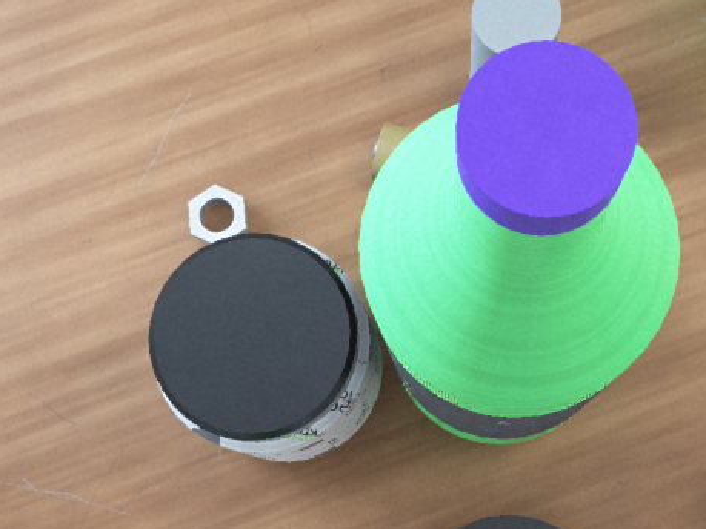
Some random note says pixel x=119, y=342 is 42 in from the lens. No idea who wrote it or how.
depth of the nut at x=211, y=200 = 22 in
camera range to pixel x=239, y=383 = 18 in
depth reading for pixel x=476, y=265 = 12 in
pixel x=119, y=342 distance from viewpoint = 22 in
